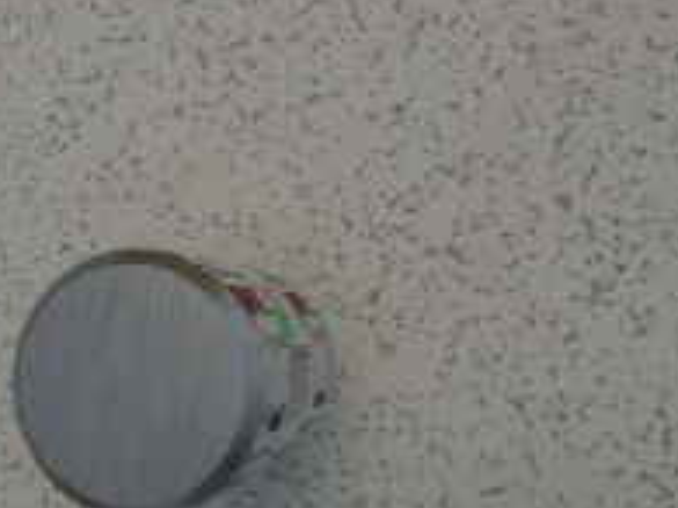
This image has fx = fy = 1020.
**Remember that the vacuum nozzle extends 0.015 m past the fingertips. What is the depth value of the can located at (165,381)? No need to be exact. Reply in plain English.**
Approximately 0.24 m.

